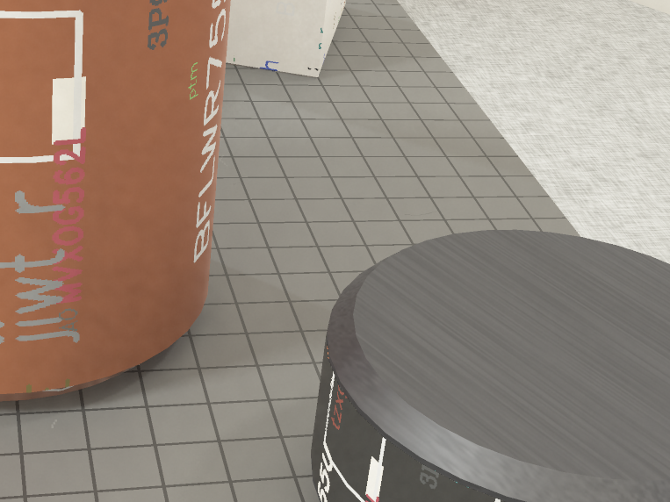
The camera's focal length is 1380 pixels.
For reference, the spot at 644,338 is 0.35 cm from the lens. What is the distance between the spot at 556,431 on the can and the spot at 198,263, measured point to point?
~9.1 cm
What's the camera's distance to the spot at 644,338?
Roughly 24 cm. The 0.35 cm figure must have the wrong number or unit.
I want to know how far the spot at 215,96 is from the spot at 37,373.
~6.1 cm
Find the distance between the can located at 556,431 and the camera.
~21.2 cm
